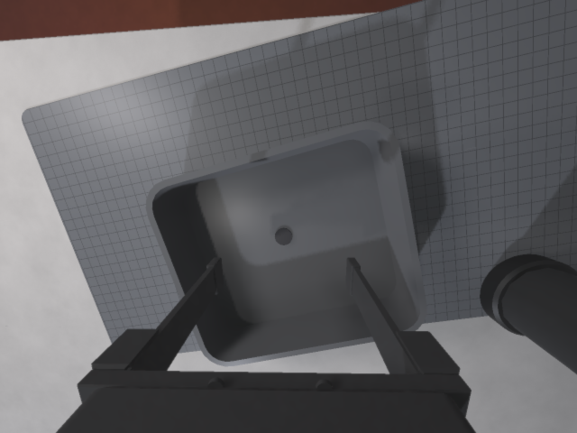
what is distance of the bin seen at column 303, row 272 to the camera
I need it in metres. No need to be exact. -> 0.26 metres
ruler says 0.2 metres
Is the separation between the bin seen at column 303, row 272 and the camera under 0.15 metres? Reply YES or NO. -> NO
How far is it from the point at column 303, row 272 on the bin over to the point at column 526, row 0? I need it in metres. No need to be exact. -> 0.26 metres
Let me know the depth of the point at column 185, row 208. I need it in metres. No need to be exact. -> 0.2 metres
